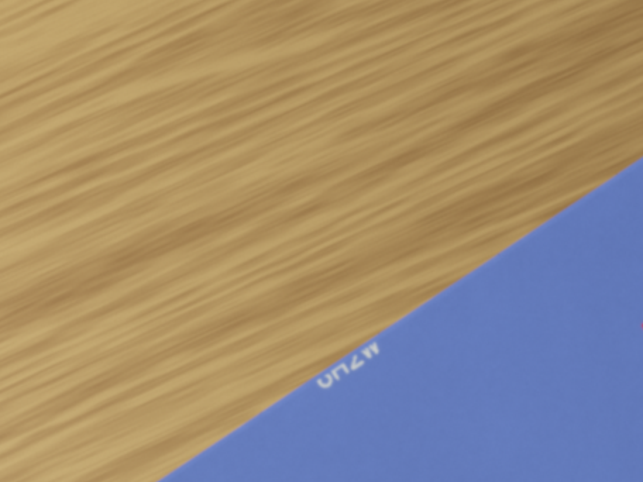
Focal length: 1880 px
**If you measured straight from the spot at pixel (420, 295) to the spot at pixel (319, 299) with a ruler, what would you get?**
About 71 millimetres apart.

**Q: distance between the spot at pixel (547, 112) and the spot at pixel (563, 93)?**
The distance is about 18 millimetres.

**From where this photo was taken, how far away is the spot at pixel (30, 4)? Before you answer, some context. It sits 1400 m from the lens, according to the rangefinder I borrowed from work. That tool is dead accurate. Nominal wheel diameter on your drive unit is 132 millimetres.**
It looks closer to 1378 millimetres, so I'd double-check that 1400 m.

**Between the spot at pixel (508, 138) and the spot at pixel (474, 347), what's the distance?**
Close to 1102 millimetres.

